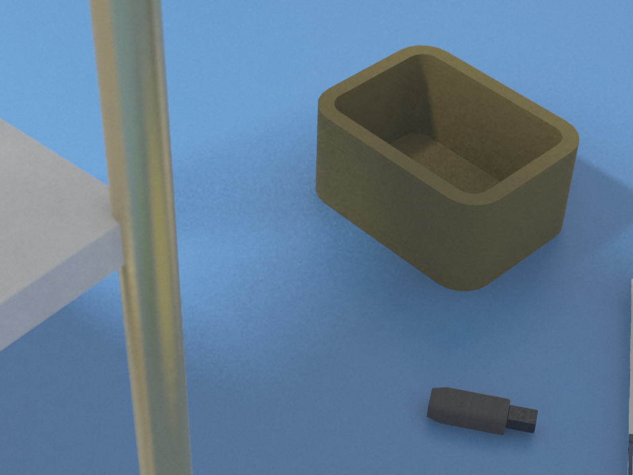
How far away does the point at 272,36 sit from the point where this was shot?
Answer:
776mm
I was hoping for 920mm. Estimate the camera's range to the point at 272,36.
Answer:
776mm
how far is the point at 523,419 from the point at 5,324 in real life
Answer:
316mm
